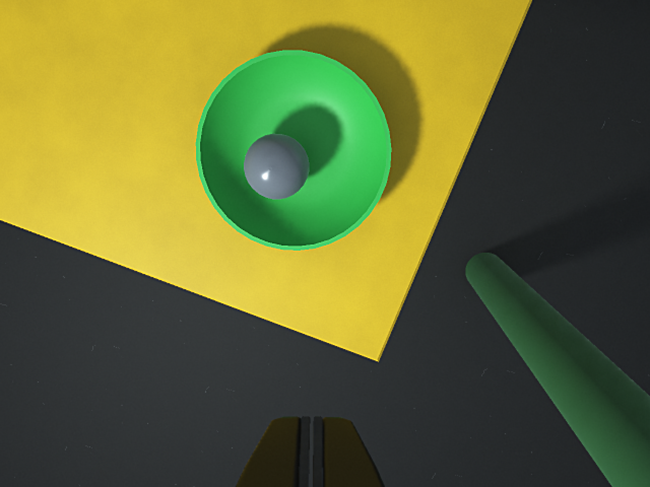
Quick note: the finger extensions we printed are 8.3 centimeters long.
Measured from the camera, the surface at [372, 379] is 125.4 centimeters away.
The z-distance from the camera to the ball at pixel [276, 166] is 30.3 centimeters.
